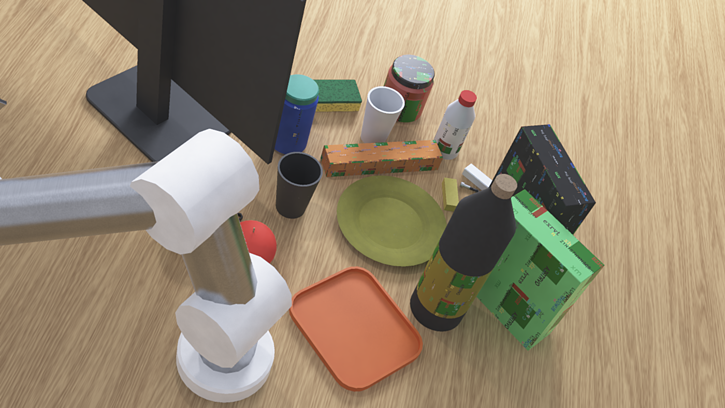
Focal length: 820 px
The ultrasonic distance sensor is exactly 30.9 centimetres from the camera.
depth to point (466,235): 110.5 centimetres
